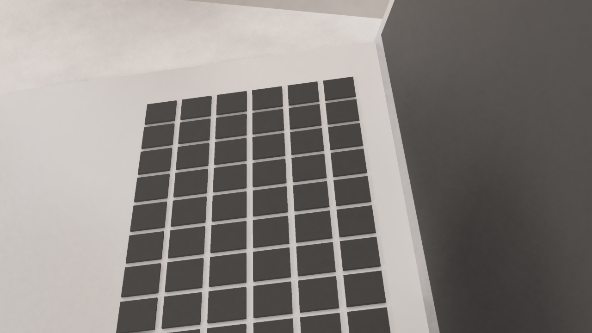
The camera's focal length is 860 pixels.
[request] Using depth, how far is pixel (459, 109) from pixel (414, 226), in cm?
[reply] Just about 5.8 cm.
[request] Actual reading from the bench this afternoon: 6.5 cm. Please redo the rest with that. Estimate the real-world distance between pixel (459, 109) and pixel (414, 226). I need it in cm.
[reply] 6.5 cm
